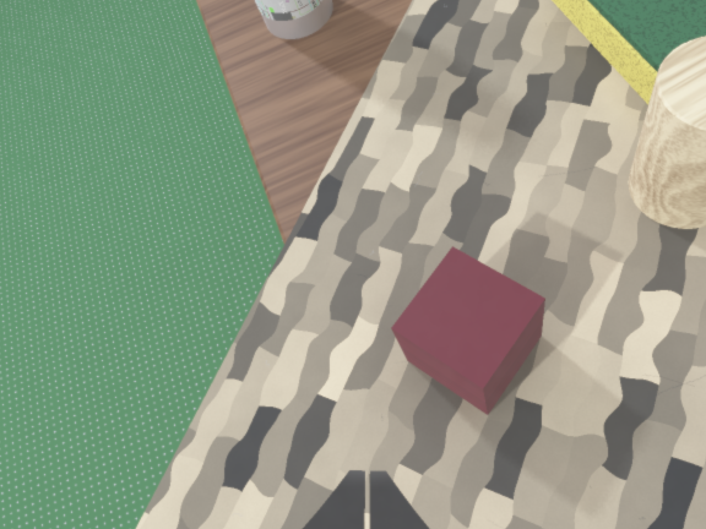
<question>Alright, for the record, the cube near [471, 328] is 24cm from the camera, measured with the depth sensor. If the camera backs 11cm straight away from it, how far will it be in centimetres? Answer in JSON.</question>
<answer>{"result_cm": 35}</answer>
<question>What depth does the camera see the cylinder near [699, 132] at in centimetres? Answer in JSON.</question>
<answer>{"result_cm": 23}</answer>
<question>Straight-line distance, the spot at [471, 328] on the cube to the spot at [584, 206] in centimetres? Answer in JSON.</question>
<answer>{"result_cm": 10}</answer>
